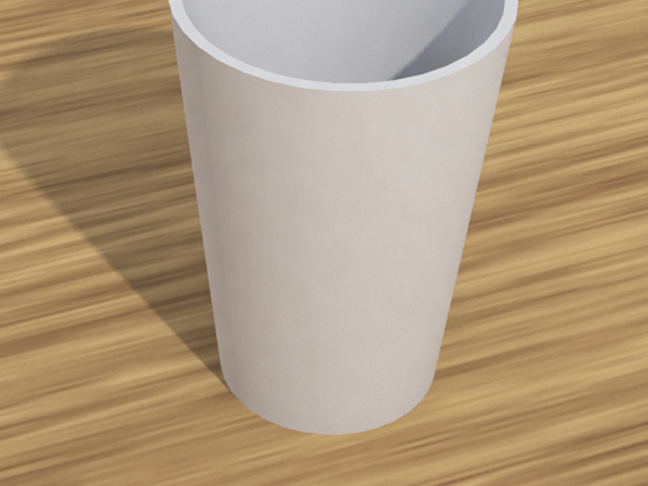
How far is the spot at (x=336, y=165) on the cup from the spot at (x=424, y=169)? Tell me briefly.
Around 2.2 cm.
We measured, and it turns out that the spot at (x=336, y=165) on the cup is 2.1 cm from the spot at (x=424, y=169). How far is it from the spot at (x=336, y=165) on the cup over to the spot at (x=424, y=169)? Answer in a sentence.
It comes to 2.1 cm.
